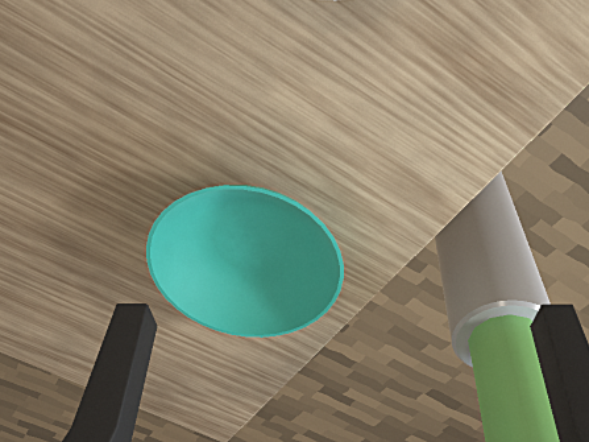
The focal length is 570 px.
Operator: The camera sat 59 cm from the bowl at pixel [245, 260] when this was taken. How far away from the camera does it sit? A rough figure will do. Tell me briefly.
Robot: I'll go with the given 59 cm.
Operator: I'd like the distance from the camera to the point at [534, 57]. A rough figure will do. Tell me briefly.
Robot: Depth: 44 cm.
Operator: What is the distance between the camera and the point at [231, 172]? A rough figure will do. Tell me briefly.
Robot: The camera is 53 cm from the point at [231, 172].
